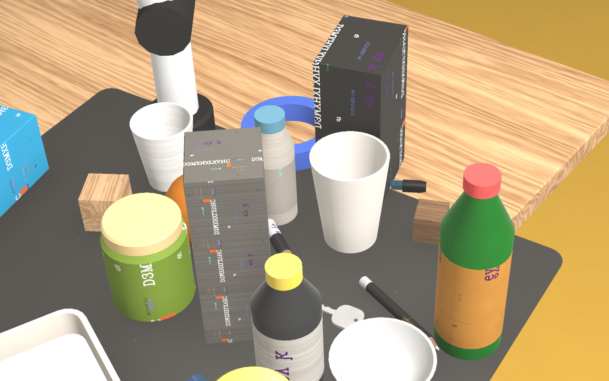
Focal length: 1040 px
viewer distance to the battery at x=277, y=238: 103.7 cm
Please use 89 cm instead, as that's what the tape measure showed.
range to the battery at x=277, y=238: 89 cm
